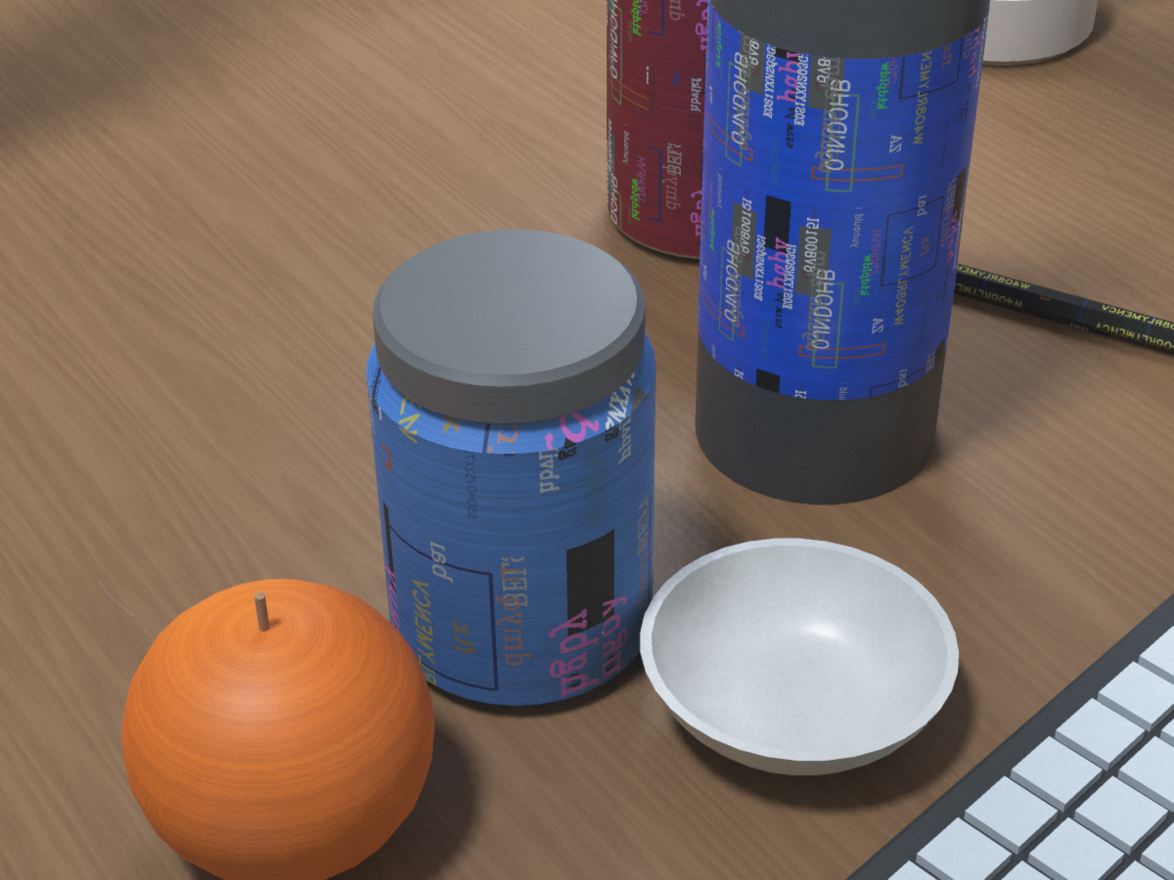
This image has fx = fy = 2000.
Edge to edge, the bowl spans 8.2 centimetres.
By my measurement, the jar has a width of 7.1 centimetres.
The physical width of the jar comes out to 7.1 centimetres.
